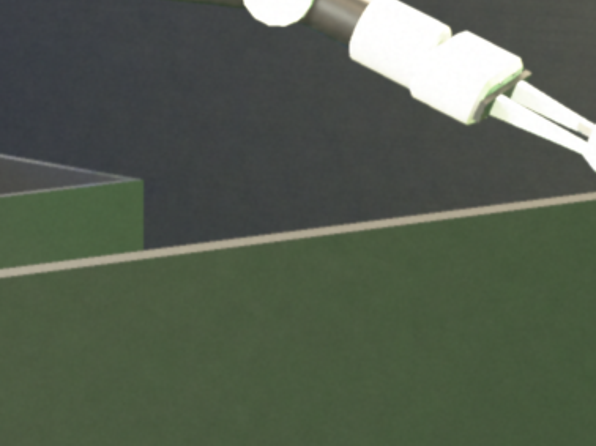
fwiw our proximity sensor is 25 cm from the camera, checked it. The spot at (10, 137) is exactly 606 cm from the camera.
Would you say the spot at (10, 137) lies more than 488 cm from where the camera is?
Yes
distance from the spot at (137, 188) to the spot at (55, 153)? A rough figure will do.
About 393 cm
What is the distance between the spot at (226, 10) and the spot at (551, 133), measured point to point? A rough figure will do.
About 359 cm
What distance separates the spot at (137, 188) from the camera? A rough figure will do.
About 207 cm
